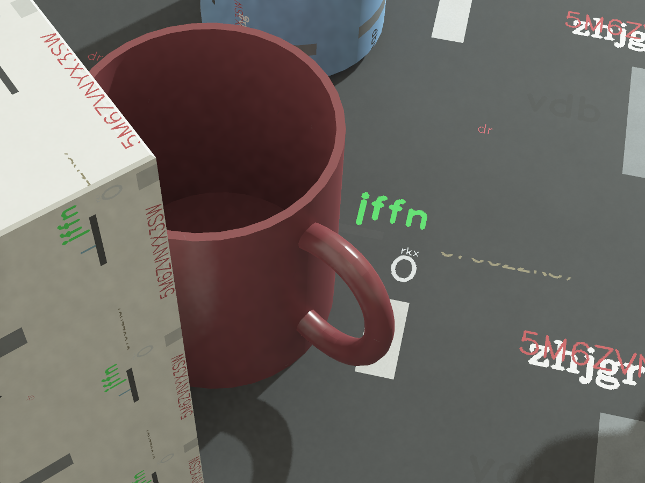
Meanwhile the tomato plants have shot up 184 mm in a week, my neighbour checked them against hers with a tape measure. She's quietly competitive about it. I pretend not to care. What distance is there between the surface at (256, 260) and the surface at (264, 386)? Measured point to point, the surface at (256, 260) and the surface at (264, 386) are 83 mm apart.
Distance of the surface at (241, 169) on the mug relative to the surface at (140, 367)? The vector from the surface at (241, 169) on the mug to the surface at (140, 367) has a length of 167 mm.
